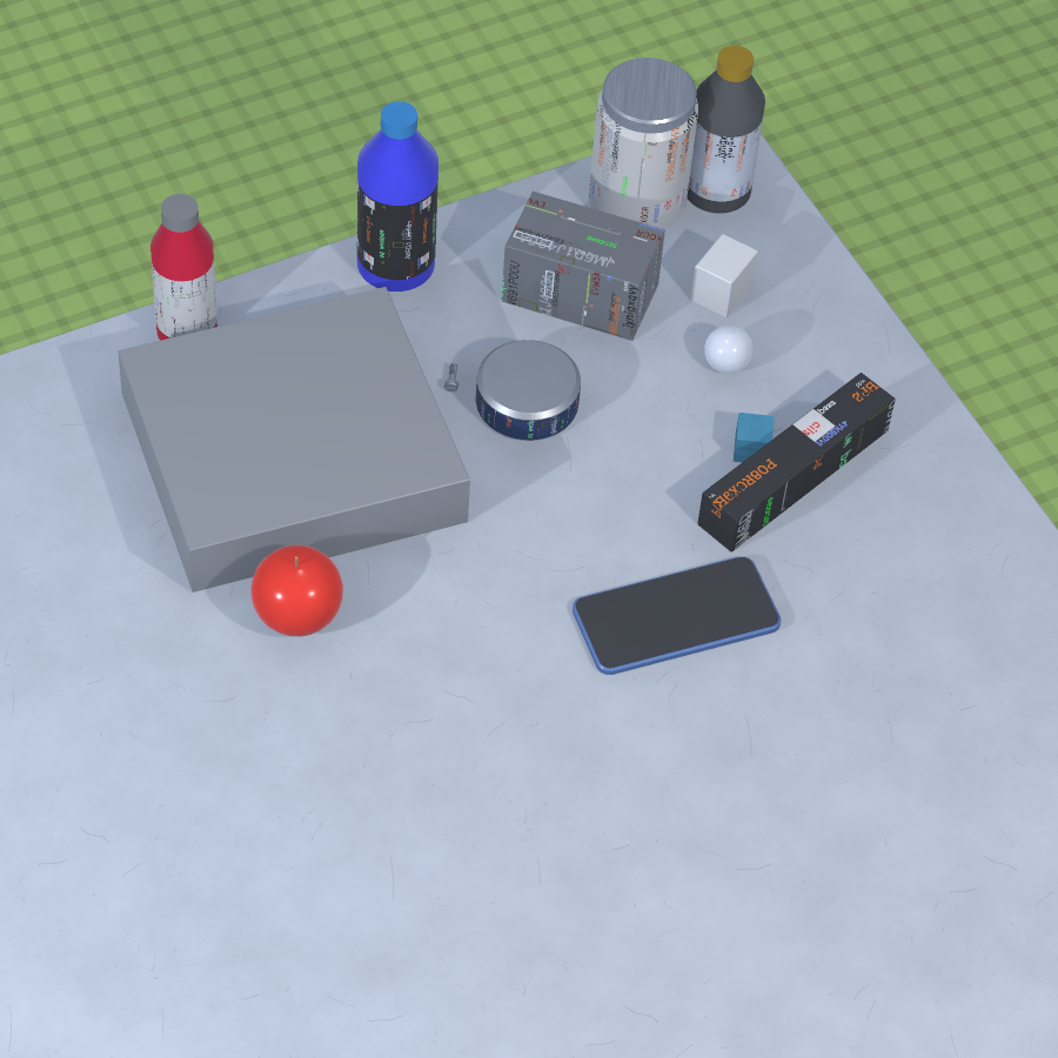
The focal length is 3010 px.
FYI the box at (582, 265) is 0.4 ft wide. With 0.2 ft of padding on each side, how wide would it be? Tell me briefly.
Going by the figure you gave, it's 0.8 ft.
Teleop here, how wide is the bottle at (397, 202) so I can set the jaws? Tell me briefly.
The bottle at (397, 202) measures 0.2 ft across.
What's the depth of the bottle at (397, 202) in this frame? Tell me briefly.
In camera coordinates, the bottle at (397, 202) has a depth of 7.6 ft.
